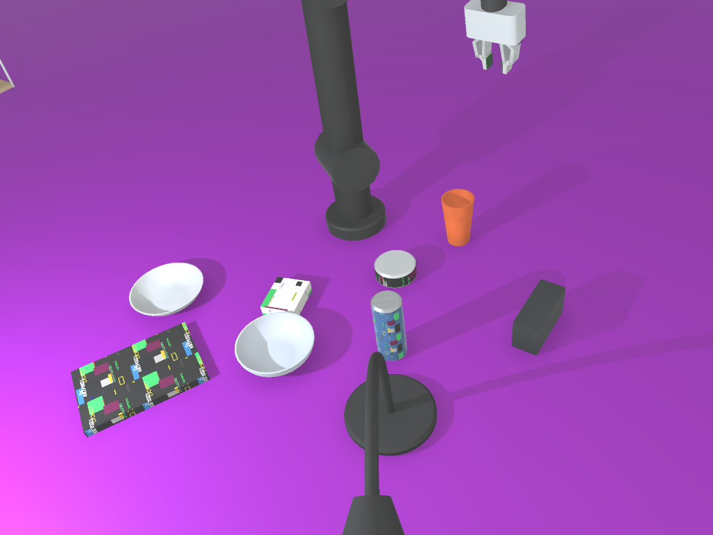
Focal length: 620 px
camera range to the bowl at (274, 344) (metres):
1.18
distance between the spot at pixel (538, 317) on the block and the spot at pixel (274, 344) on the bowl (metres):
0.49
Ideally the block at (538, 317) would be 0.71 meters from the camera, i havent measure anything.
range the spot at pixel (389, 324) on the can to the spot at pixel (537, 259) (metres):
0.4
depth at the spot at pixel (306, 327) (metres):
1.17
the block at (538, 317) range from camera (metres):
1.07
